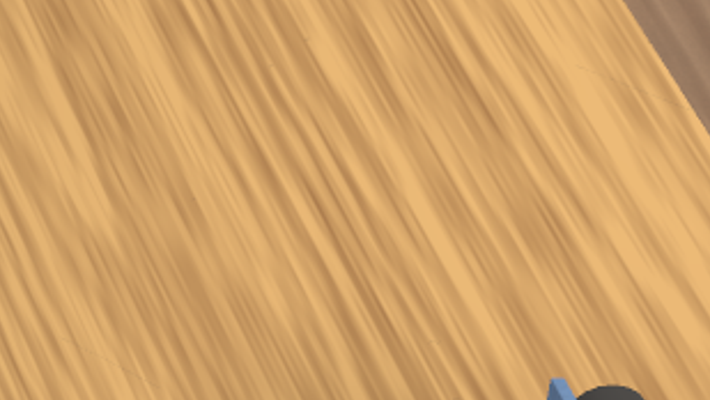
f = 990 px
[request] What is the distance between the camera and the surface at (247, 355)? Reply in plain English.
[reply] About 29.5 centimeters.
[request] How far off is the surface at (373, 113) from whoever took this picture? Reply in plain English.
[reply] Roughly 30.7 centimeters.
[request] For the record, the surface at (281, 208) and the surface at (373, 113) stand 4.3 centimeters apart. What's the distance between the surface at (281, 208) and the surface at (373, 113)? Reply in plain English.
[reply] According to the information above, 4.3 centimeters.
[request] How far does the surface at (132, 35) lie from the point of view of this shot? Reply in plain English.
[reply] It's 33.6 centimeters away.
